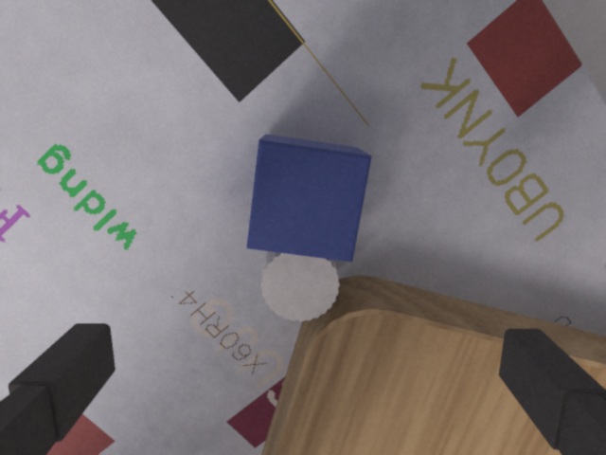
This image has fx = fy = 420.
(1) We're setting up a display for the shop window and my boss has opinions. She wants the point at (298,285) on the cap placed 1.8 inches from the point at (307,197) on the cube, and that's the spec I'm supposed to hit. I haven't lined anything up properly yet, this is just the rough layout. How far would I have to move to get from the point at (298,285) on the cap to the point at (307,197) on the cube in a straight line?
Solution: 1.5 inches
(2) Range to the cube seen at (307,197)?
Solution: 5.6 inches
